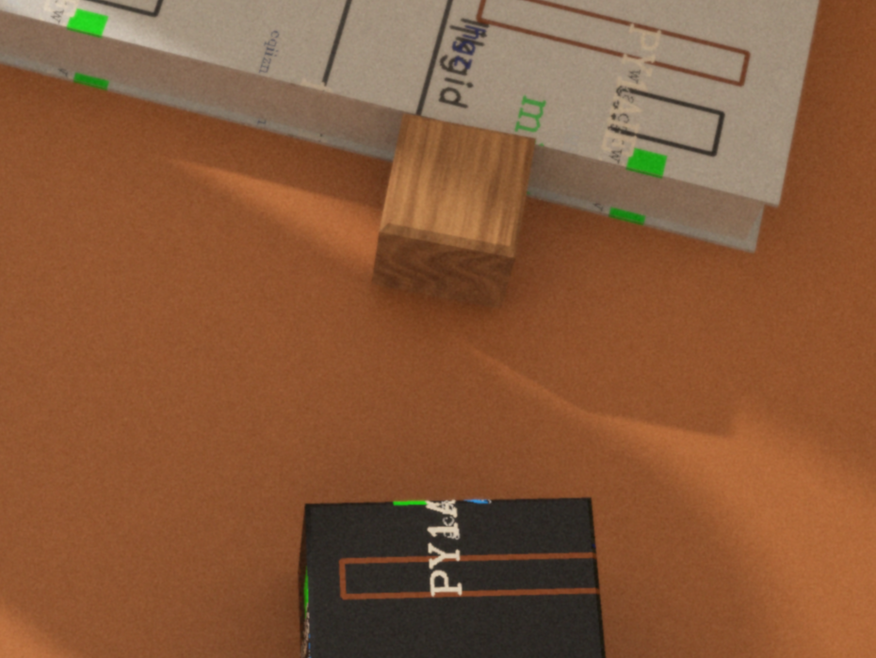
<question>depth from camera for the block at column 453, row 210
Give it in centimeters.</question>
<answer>35.1 centimetres</answer>
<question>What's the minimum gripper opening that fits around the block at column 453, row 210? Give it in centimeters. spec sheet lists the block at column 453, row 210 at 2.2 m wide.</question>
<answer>2.2 m can't be right. It looks like about 2.2 centimetres.</answer>
